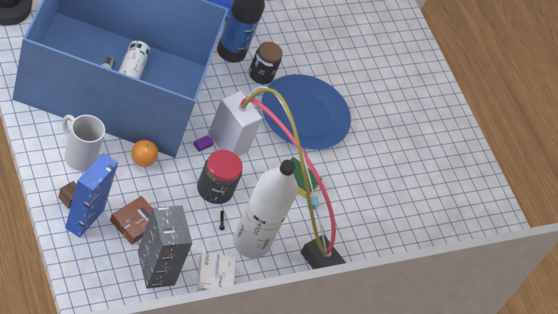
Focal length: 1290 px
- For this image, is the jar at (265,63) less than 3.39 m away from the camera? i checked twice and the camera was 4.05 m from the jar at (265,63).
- no
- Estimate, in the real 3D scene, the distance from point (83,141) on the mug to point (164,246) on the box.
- I get 0.44 m.
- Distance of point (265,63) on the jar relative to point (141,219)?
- 0.69 m
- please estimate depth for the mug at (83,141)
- That's 3.65 m.
